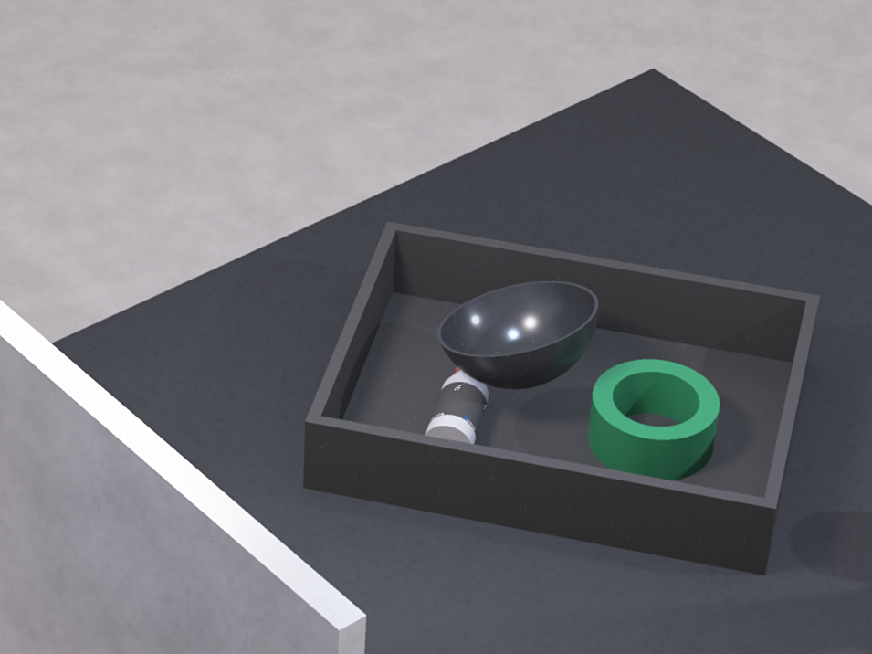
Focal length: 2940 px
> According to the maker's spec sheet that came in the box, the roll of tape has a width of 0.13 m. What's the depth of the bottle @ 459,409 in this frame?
about 3.08 m
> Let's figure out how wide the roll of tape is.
0.13 m
